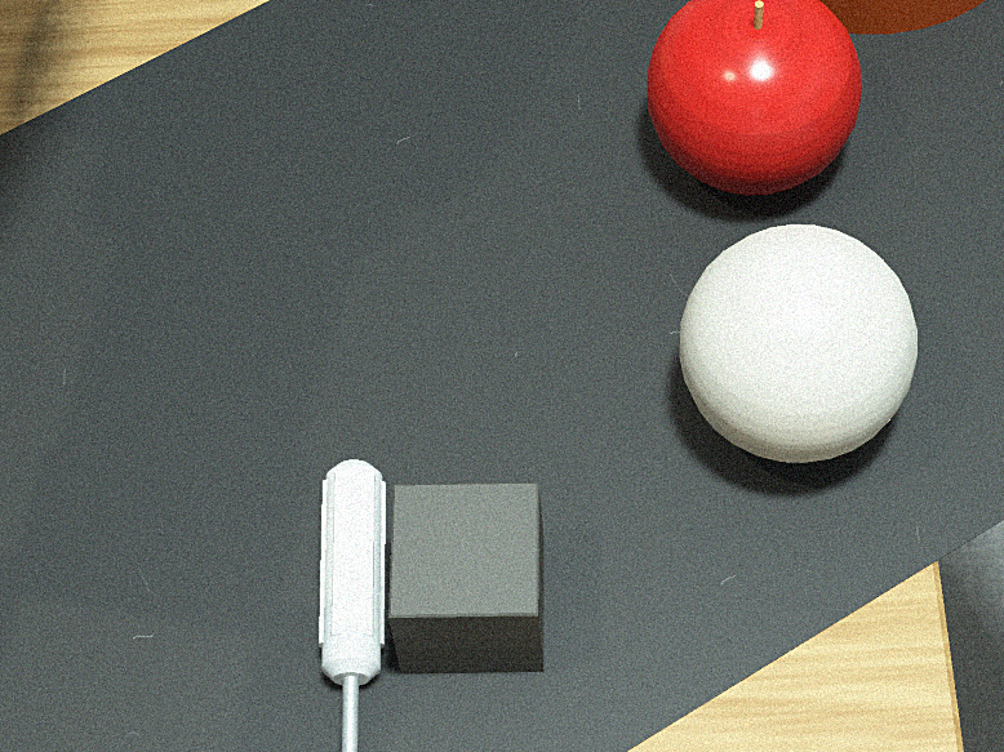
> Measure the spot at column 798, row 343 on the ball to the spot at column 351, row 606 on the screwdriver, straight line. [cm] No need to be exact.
It comes to 14 centimeters.
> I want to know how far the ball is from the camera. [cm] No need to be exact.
Somewhere near 66 centimeters.
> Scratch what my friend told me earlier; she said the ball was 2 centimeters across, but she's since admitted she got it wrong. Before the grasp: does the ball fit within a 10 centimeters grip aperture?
Yes.
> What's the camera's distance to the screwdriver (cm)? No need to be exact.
Roughly 68 centimeters.
